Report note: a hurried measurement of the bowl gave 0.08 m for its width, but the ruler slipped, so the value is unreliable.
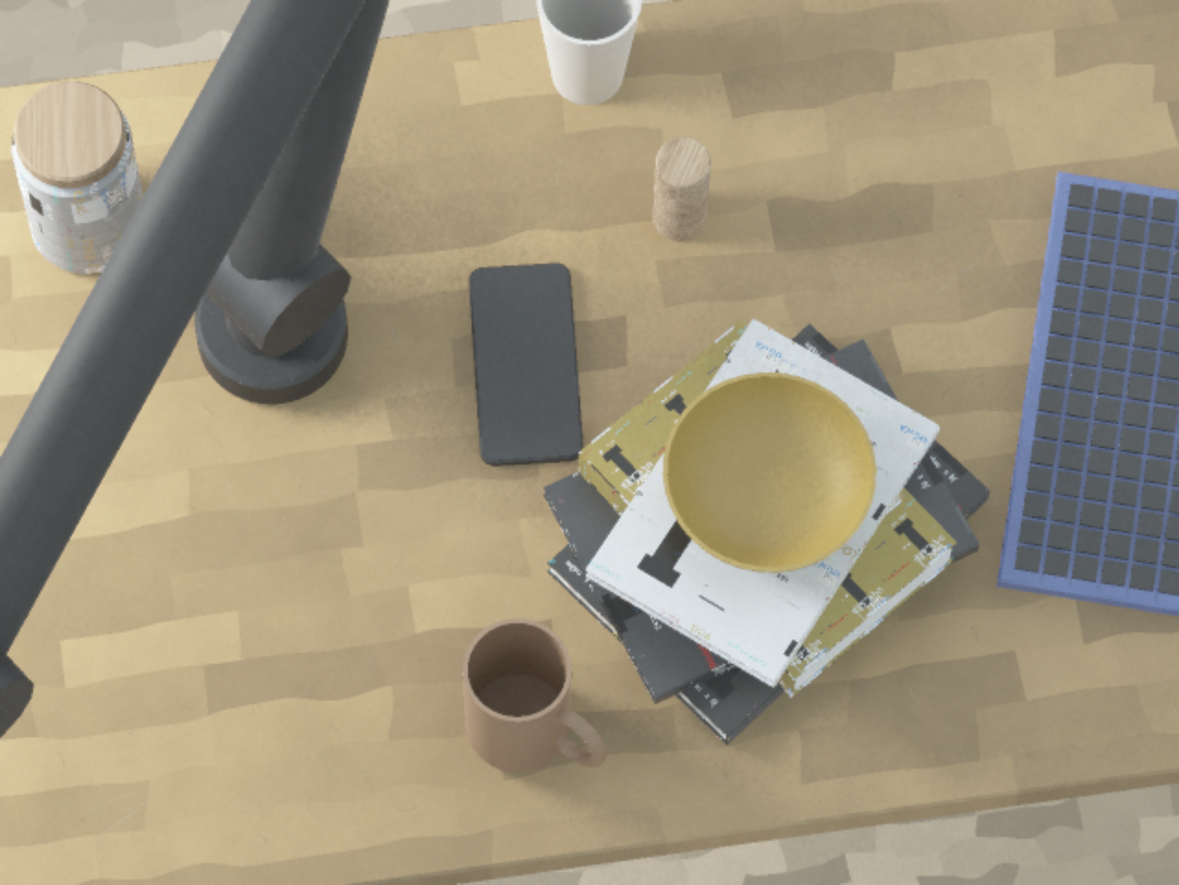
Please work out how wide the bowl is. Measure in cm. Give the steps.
Distance ~ 307.8 cm
Edge pixels: (664, 472), (875, 472)
Size in pixels = 875 - 664 = 211 px
Focal length ~ 4800 px
Real size = distance * size in pixels / focal length = 307.8 * 211 / 4800 = 13.5 cm
